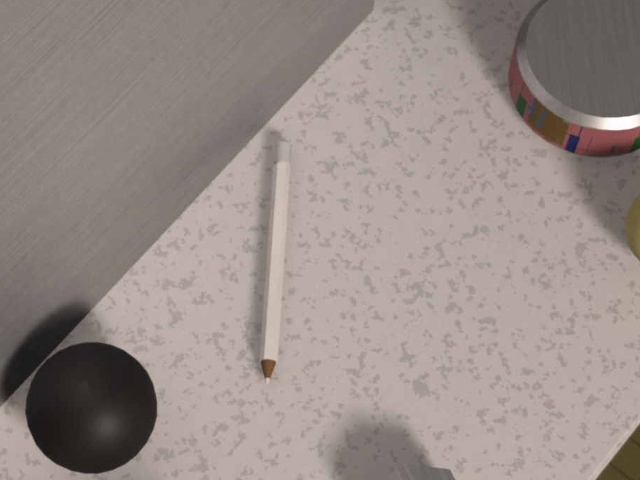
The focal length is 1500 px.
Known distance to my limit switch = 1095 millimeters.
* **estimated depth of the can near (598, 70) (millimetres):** 726
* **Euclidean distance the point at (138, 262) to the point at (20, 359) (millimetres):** 80
